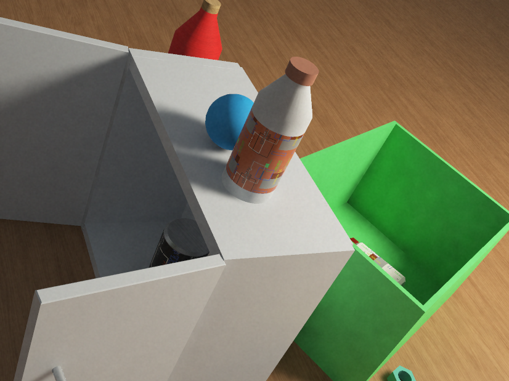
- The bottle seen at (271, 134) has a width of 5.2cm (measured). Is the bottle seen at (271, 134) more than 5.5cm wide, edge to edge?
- No.
